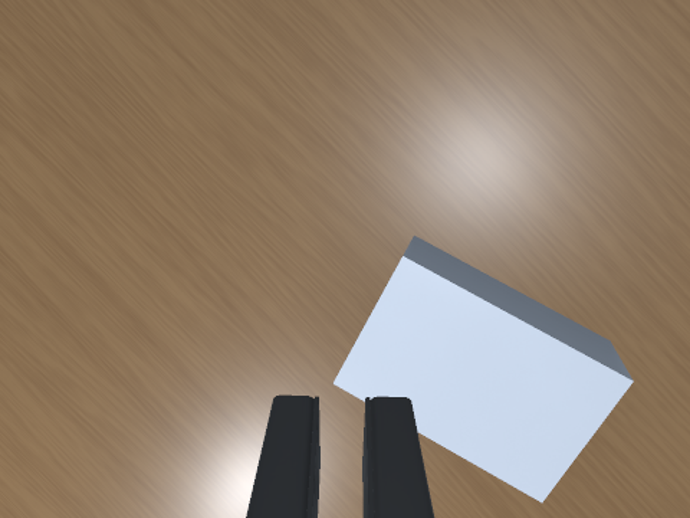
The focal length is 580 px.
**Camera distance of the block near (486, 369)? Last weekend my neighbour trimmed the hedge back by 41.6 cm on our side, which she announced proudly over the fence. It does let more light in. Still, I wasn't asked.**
roughly 18.7 cm

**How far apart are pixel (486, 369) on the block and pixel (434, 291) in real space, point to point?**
roughly 3 cm

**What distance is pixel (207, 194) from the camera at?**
roughly 23 cm

